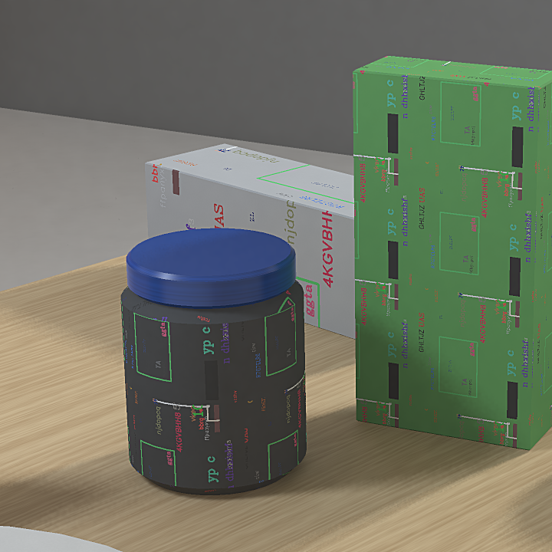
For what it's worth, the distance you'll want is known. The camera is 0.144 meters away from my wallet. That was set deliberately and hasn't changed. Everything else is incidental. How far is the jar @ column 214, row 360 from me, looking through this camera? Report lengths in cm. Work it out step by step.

Physical span ≈ 7.9 cm
Edges: (124, 363), (304, 360)
Span in the image = √((304 - 124)² + (363 - 360)²) = 180 px
Focal length ≈ 1780 px
Depth = focal length × physical span / span in the image = 1780 × 7.9 / 180 = 78.1 cm
